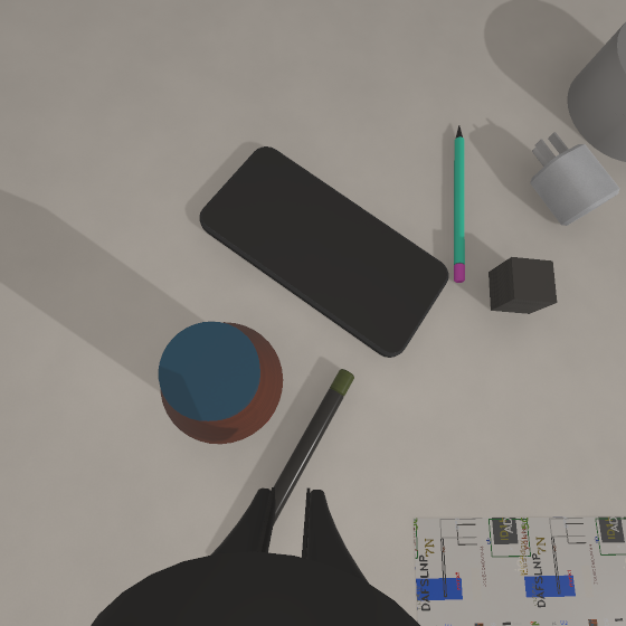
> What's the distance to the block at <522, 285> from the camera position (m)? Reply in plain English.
Depth: 0.248 metres.
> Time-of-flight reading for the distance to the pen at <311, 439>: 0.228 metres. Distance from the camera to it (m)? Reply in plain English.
0.228 metres.
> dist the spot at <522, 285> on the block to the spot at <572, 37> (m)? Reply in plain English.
It comes to 0.252 metres.
